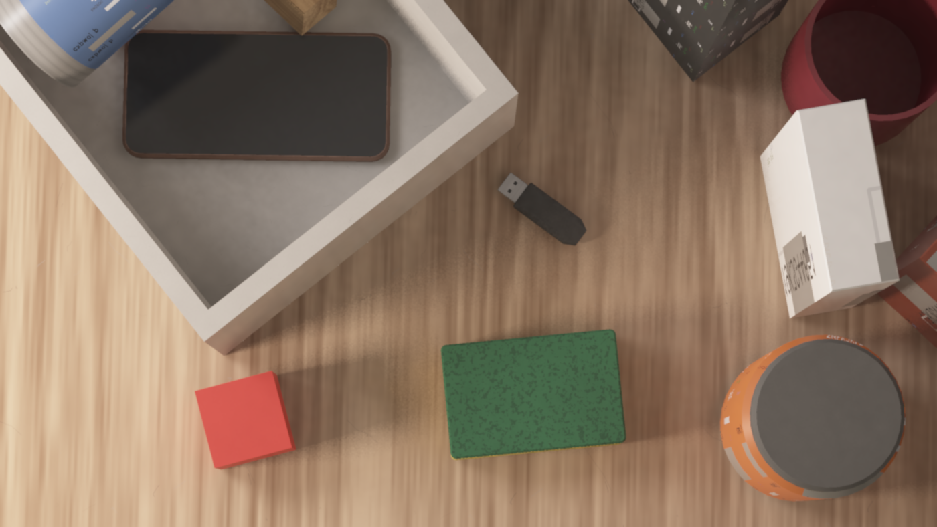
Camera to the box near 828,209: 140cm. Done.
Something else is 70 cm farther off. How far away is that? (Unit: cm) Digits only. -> 210
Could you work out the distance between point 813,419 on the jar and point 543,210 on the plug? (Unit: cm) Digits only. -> 22
